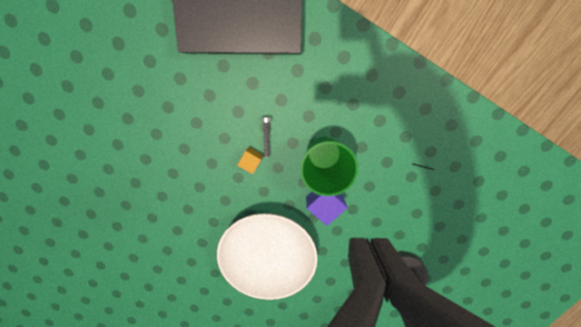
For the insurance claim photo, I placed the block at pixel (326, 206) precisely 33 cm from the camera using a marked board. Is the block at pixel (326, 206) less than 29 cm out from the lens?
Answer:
No
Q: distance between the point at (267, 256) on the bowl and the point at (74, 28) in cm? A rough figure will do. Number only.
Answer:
36
